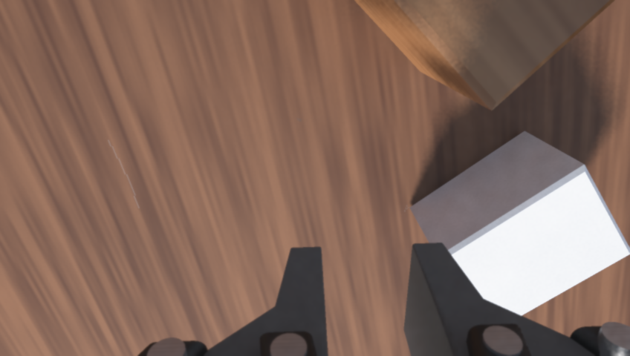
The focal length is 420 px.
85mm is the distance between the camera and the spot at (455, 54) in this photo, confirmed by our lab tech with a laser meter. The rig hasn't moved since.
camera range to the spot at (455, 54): 85mm
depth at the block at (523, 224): 128mm
